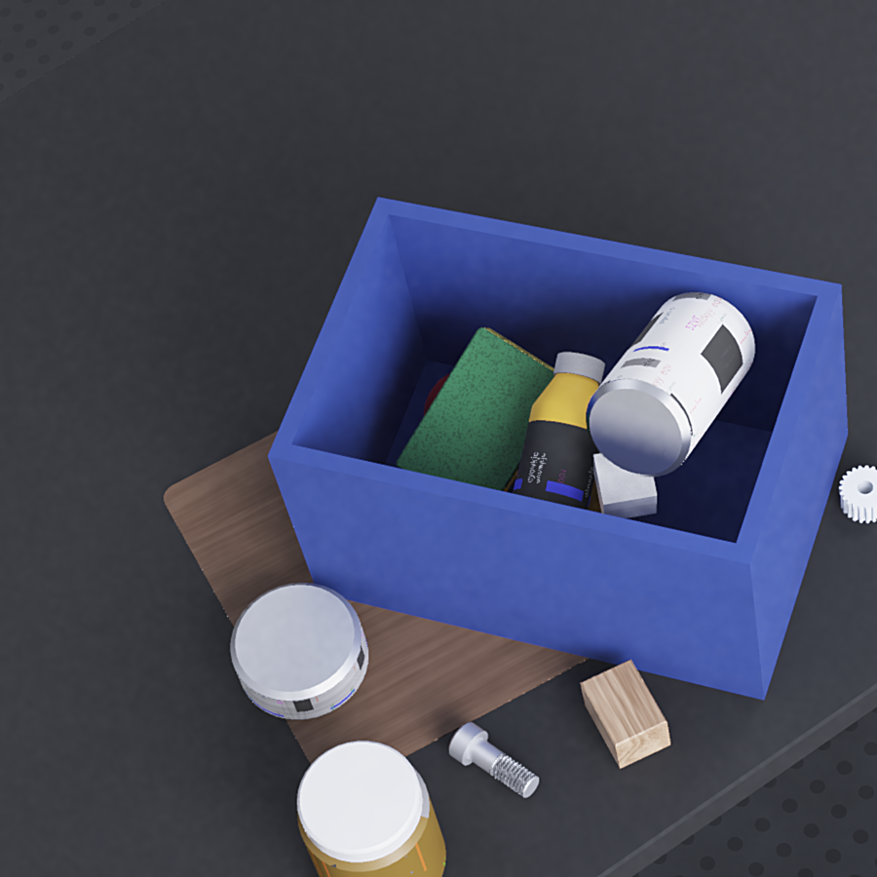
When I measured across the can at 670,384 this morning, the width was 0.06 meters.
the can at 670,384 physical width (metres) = 0.06
